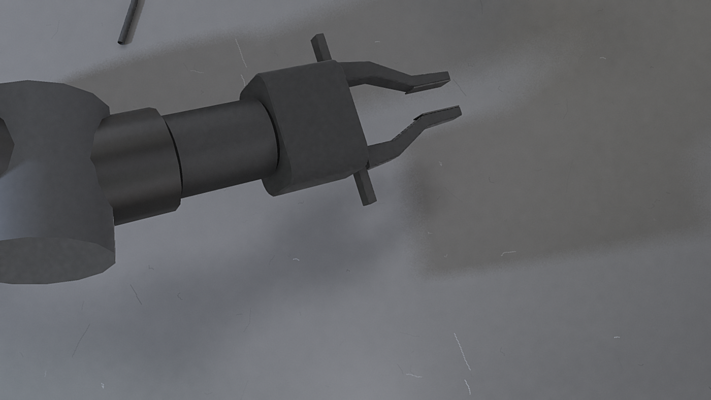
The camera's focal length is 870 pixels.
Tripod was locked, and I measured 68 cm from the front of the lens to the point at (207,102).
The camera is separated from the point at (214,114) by 50 cm.
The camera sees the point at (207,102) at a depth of 68 cm.
